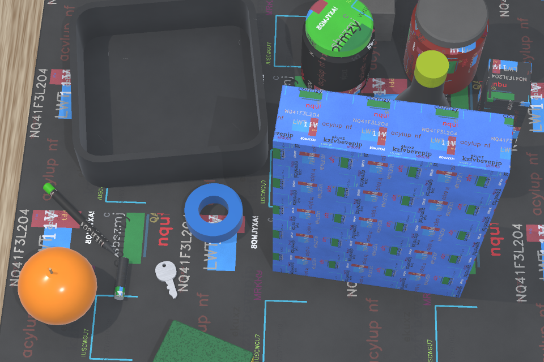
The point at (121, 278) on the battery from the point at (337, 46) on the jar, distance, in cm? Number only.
33
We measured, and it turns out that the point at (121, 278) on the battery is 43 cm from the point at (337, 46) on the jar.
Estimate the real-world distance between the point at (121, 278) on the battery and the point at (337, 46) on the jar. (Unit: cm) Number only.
43
